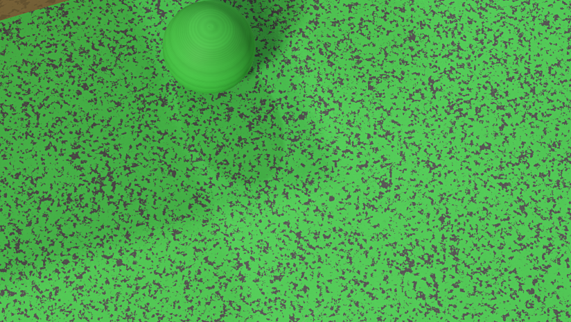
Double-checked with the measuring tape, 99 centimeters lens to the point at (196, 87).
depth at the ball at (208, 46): 98 centimeters.
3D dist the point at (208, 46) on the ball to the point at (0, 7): 10 centimeters.
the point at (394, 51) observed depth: 103 centimeters.
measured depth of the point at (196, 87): 99 centimeters.
